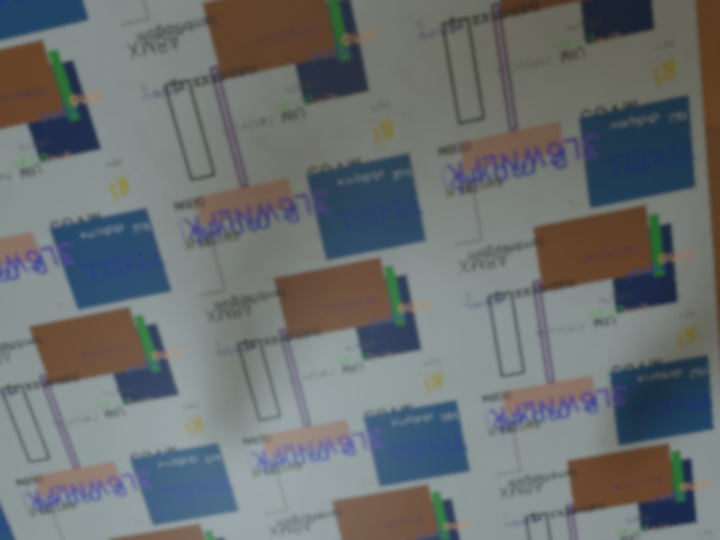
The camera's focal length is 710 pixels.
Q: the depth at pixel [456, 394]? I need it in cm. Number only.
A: 14.6
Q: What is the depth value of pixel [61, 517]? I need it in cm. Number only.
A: 15.8
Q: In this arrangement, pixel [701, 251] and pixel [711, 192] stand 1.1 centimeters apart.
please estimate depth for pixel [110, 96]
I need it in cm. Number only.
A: 12.9
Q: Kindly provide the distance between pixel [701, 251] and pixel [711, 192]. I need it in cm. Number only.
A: 1.1
